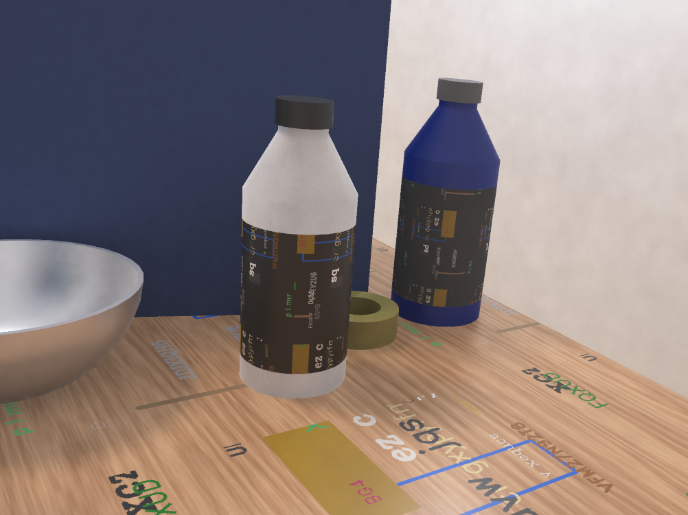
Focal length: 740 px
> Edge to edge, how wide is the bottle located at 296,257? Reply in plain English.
59 millimeters, roughly.
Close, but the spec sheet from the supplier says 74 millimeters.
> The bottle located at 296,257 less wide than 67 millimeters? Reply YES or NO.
NO
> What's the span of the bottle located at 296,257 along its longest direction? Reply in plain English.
It's 201 millimeters long.
